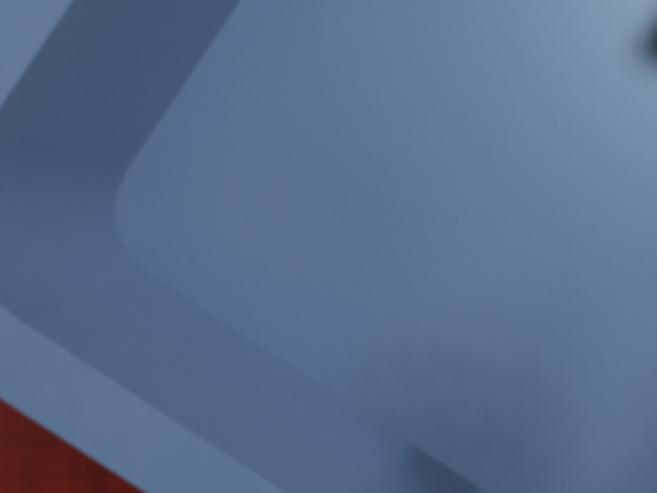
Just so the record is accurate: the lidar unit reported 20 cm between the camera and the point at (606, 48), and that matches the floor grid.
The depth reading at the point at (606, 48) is 20 cm.
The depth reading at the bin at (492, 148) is 20 cm.
